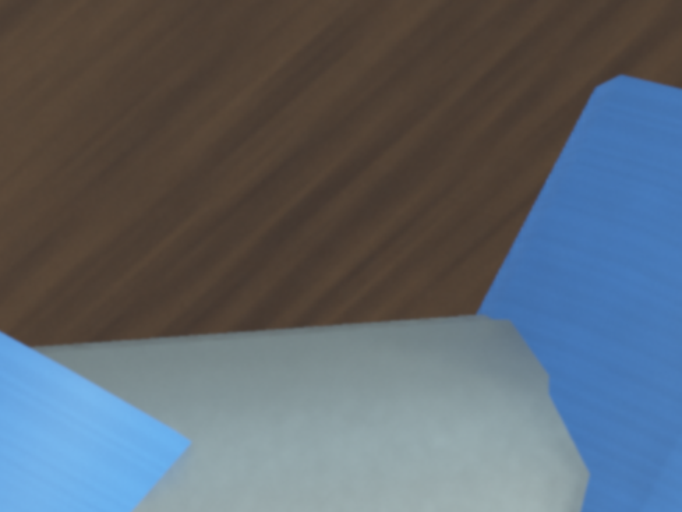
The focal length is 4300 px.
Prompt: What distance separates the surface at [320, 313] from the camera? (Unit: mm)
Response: 1042mm

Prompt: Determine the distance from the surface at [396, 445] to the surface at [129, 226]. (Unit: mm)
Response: 429mm

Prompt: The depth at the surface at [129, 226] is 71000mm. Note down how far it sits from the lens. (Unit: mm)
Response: That 71000mm doesn't fit this picture. I'd estimate 1049mm.

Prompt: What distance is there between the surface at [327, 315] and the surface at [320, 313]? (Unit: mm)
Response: 2mm

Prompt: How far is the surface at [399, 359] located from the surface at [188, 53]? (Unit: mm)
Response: 422mm

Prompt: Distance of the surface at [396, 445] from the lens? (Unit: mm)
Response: 626mm

